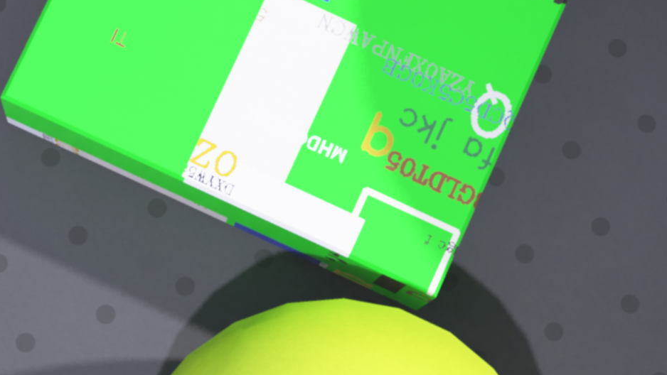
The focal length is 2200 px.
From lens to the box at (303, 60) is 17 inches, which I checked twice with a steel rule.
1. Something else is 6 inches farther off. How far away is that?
23 inches
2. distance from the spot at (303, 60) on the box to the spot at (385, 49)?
0.6 inches
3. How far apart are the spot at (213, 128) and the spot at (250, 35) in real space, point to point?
0.8 inches
